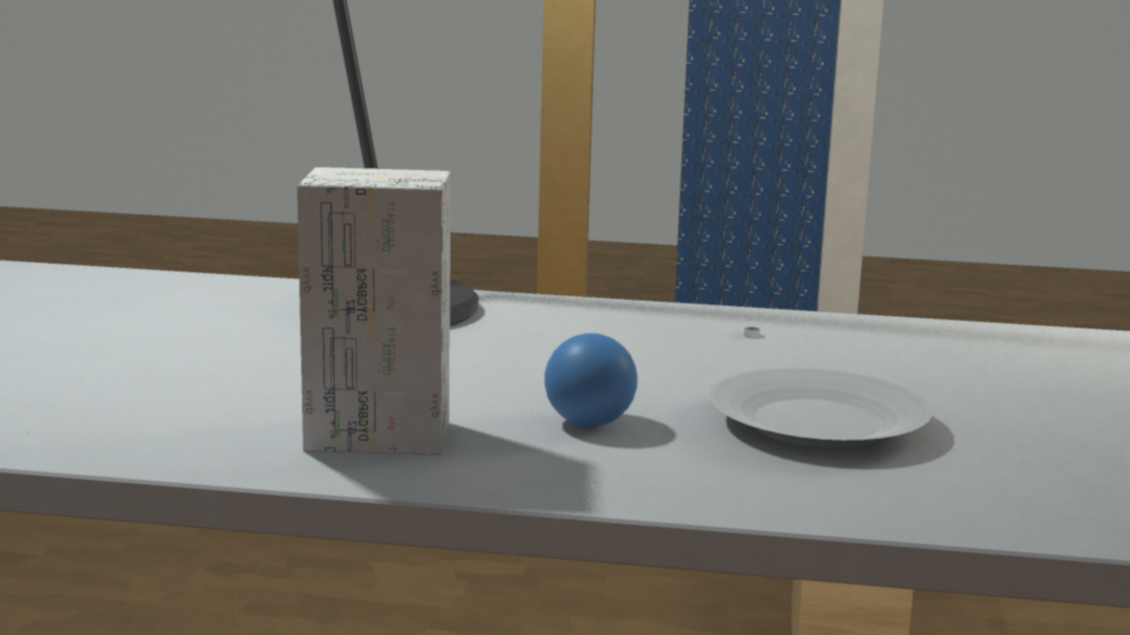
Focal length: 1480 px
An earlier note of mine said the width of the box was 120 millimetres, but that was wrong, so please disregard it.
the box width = 97 millimetres
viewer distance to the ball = 1018 millimetres
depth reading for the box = 965 millimetres
